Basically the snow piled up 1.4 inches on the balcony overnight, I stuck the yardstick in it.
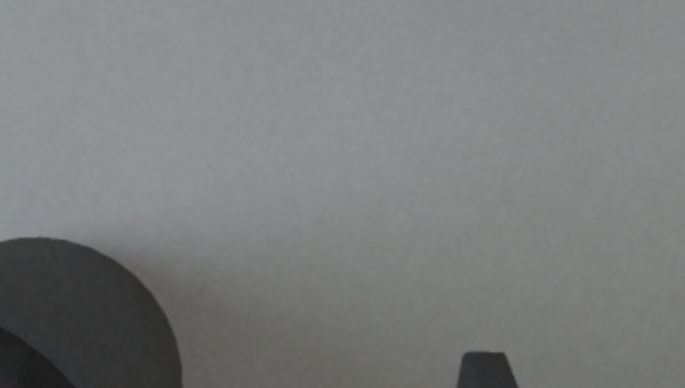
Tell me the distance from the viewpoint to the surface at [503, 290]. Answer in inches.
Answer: 9.2 inches
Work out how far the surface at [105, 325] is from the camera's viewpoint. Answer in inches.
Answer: 6 inches
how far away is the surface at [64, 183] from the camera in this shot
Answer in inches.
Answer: 8.5 inches
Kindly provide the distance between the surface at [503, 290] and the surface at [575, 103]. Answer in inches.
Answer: 2.2 inches
